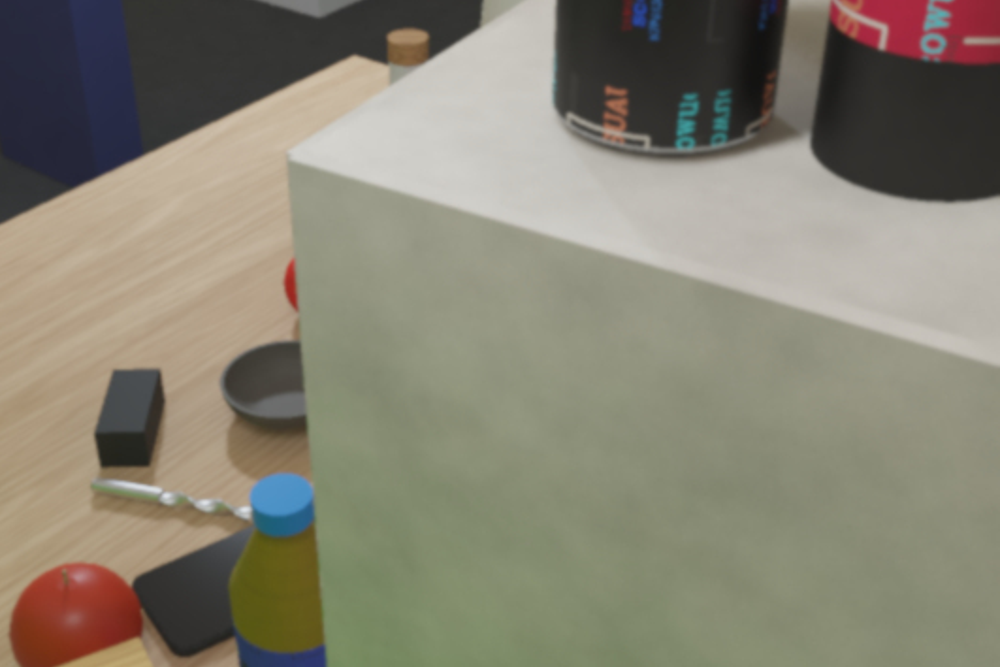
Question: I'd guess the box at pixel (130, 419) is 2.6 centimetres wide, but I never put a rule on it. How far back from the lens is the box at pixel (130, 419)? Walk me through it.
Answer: Physical span ≈ 4.1 cm
Edges: (103, 411), (159, 424)
Span in the image = √((159 - 103)² + (424 - 411)²) = 57 px
Focal length ≈ 1360 px
Depth = focal length · physical span / span in the image = 1360 · 4.1 / 57 = 97.8 cm
